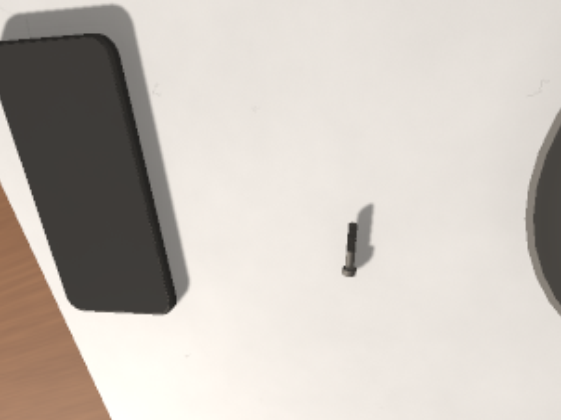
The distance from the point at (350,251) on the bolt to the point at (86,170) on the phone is 0.153m.
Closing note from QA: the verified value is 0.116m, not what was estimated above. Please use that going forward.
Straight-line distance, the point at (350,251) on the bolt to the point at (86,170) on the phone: 0.116m.
